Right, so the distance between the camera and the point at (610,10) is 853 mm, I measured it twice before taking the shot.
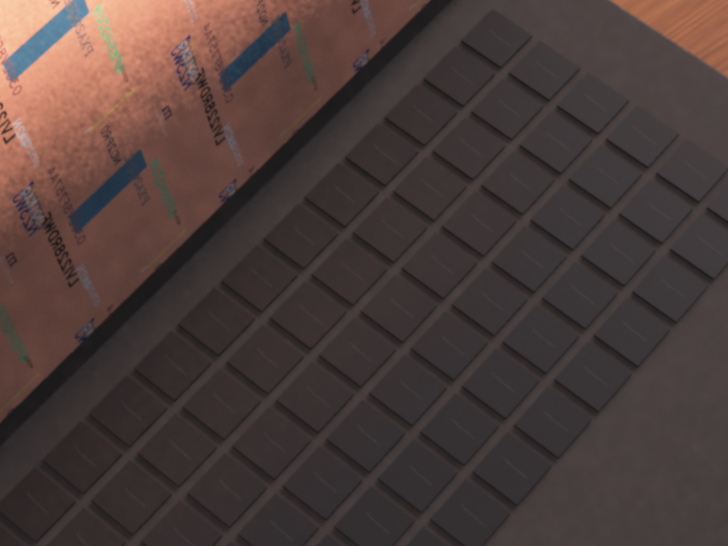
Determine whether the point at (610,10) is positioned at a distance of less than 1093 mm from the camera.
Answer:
yes
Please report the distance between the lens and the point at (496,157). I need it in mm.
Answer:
818 mm
